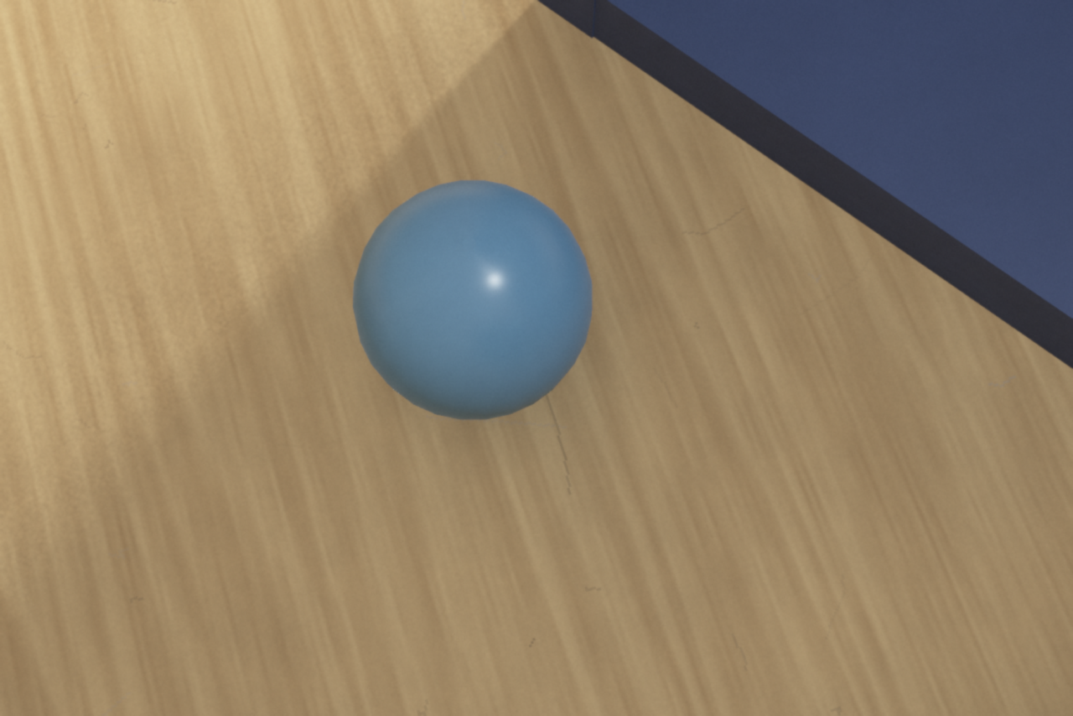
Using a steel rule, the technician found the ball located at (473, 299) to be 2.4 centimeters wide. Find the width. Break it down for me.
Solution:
True size ≈ 2.4 cm, as given
No estimate is needed, so the answer is 2.4 cm.
